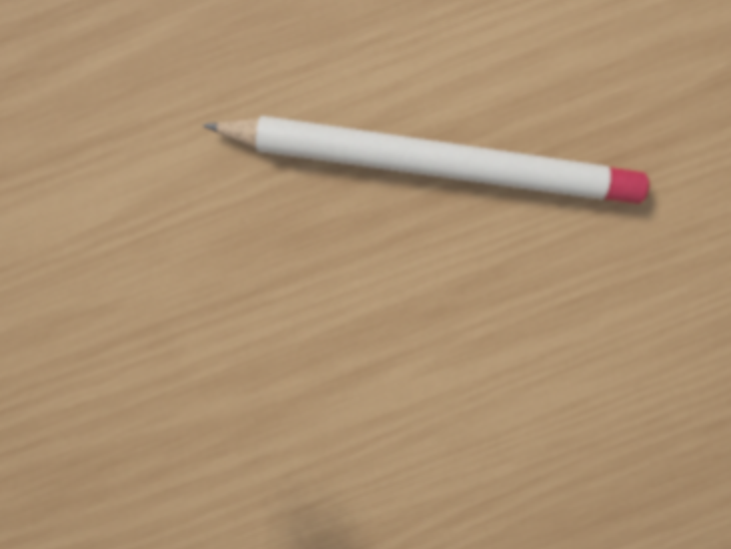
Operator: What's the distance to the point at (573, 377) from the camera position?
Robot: Roughly 0.168 m.
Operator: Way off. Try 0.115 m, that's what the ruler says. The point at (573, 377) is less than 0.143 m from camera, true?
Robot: Yes
